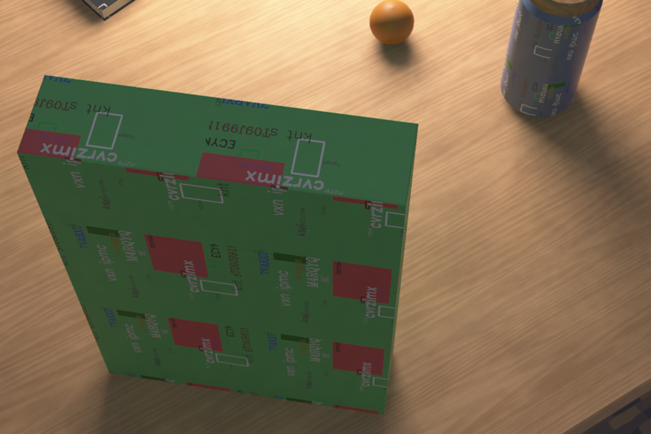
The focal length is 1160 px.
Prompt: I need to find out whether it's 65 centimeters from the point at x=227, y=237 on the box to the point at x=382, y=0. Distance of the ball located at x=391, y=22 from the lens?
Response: around 101.2 centimeters

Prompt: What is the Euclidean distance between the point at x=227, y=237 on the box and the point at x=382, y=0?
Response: around 46.8 centimeters

